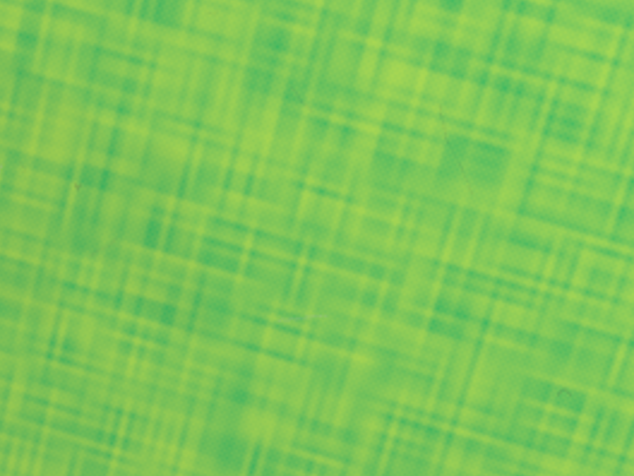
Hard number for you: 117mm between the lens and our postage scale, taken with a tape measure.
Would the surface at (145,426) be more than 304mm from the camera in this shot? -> No
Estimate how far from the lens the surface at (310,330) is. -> 230mm
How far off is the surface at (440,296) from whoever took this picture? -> 225mm
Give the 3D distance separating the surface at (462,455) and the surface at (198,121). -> 99mm
